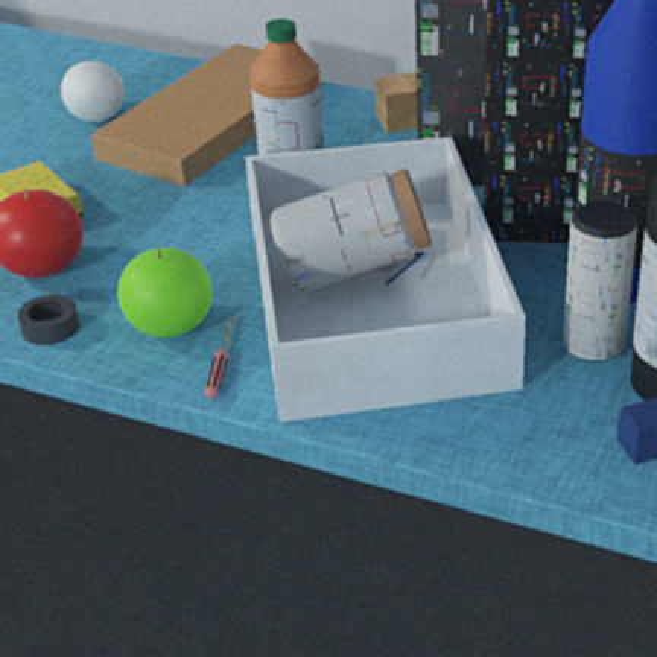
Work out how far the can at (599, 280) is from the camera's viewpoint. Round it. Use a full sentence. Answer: Measured from the camera, the can at (599, 280) is 39 inches away.
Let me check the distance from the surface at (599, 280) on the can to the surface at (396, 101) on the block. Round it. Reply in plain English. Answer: Straight-line distance, the surface at (599, 280) on the can to the surface at (396, 101) on the block: 18 inches.
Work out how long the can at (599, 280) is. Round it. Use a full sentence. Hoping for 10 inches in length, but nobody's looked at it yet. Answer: The overall length of the can at (599, 280) works out to 5 inches.
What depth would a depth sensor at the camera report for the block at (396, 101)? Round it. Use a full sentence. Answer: Relative to the camera, the block at (396, 101) sits at a depth of 54 inches.
